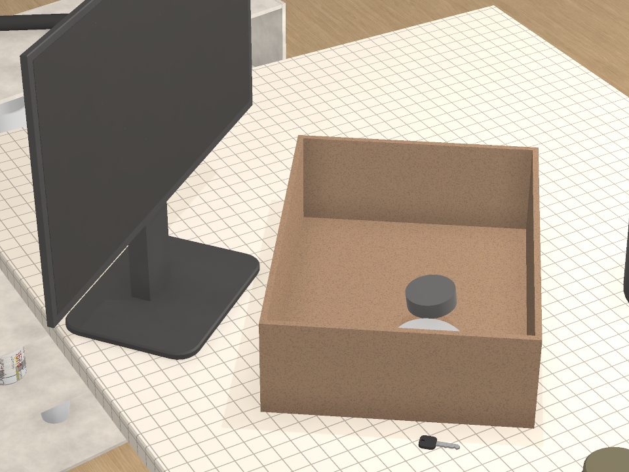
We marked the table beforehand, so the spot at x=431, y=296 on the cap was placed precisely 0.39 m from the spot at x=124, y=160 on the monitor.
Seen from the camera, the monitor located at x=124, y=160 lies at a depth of 1.91 m.
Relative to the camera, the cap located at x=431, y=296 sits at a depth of 2.02 m.
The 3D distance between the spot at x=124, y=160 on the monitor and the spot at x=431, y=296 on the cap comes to 0.39 m.
